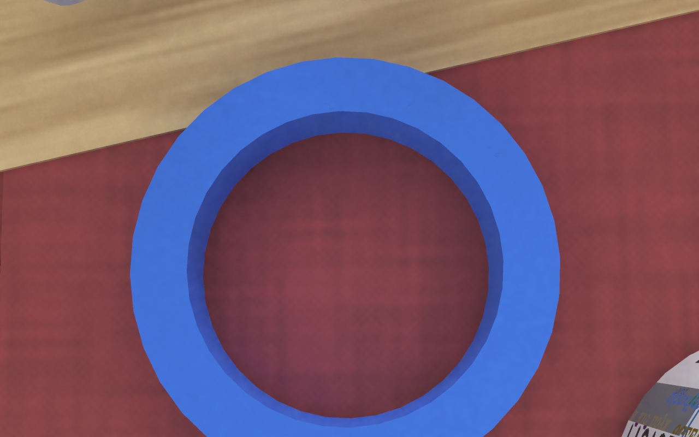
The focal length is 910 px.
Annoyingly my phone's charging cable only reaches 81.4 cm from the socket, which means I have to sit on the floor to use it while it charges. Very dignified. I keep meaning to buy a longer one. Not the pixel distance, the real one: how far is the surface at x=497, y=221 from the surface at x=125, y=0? 12 cm
